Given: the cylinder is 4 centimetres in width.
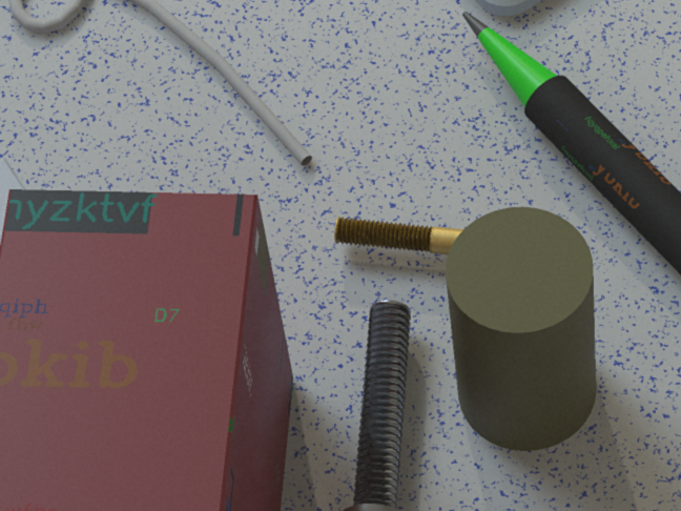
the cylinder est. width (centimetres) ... 4
